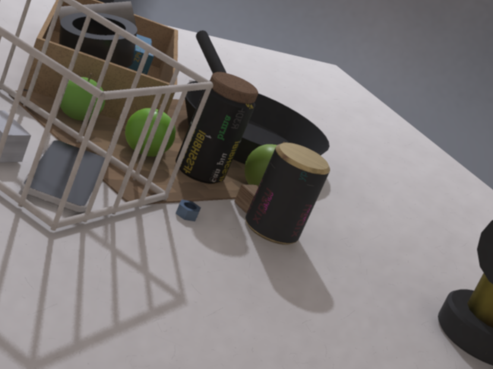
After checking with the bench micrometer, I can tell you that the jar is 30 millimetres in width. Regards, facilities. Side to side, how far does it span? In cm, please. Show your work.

True size ~ 3.0 cm (given)
Answer: 3.0 cm
